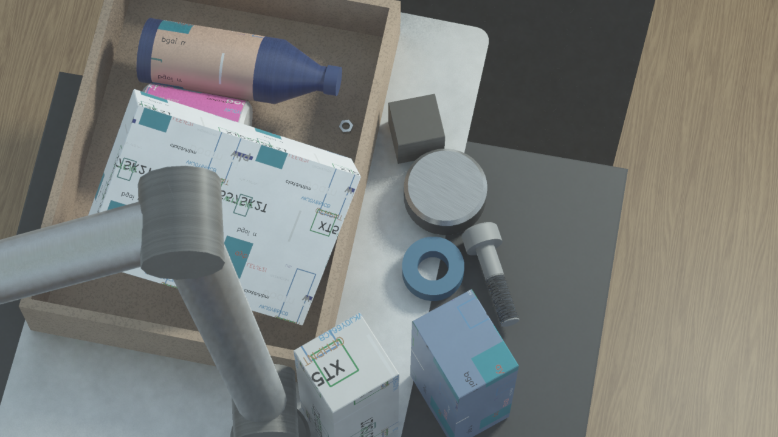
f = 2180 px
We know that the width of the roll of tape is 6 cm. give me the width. 6 cm
